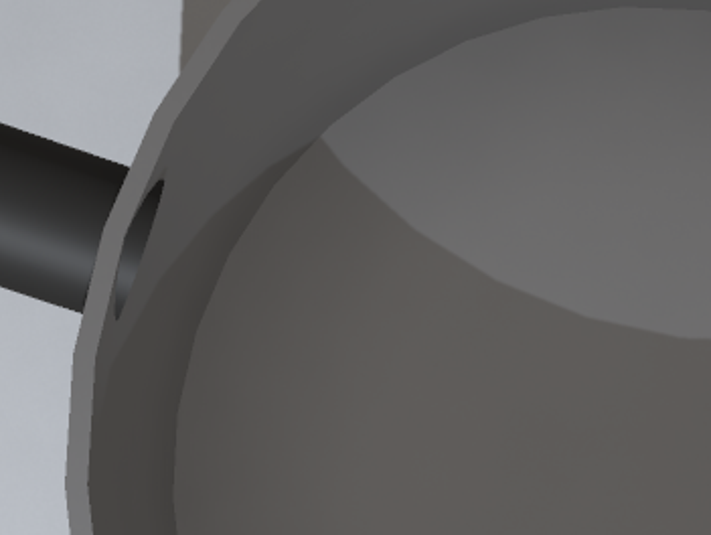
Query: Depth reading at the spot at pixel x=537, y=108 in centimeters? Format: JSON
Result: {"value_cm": 36.1}
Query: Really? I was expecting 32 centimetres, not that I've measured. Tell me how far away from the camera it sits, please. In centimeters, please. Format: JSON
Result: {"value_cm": 36.1}
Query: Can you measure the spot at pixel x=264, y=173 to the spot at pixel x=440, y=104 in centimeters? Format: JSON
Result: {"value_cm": 4.3}
